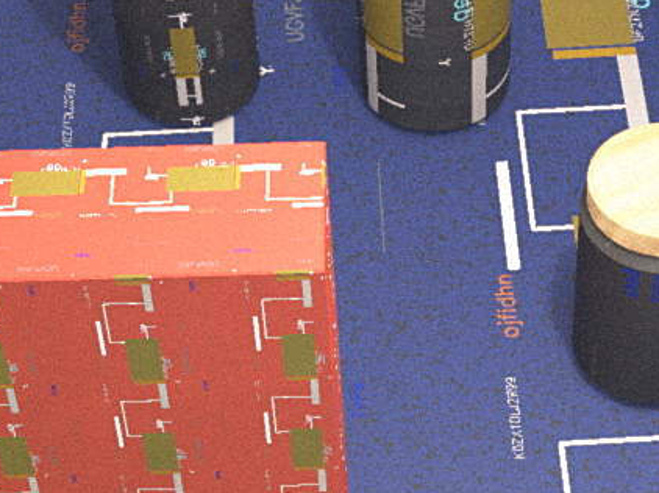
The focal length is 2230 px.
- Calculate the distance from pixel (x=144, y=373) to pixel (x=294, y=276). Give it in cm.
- About 7.1 centimeters apart.
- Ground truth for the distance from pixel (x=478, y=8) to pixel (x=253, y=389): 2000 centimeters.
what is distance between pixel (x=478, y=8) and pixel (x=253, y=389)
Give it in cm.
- It looks closer to 29.9 centimeters, so I'd double-check that 2000 centimeters.
